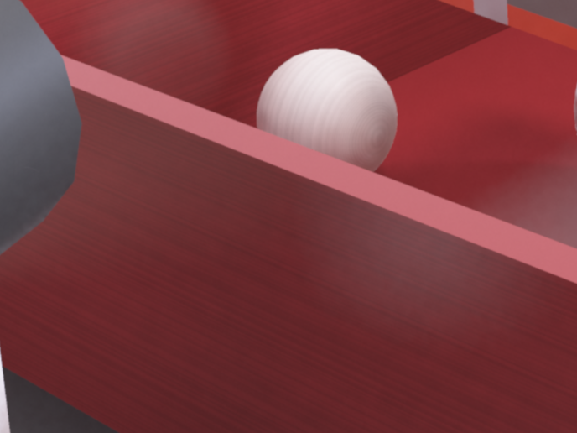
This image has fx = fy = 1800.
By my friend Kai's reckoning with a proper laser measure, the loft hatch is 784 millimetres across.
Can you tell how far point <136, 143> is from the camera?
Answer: It's about 525 millimetres away.
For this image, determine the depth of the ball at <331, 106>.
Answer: That's 699 millimetres.
